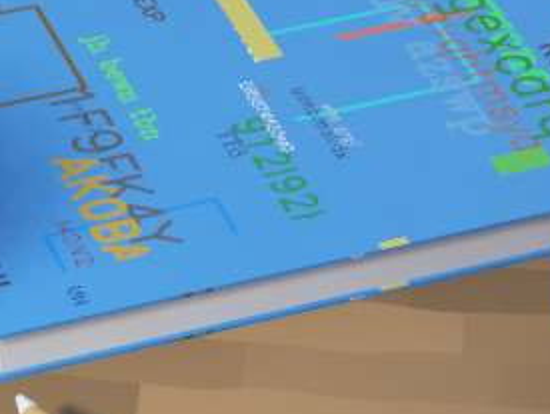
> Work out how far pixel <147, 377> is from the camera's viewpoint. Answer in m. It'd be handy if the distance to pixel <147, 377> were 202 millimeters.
0.913 metres.
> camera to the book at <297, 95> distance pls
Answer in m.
0.976 metres.
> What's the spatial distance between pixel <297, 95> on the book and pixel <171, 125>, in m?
0.03 metres.
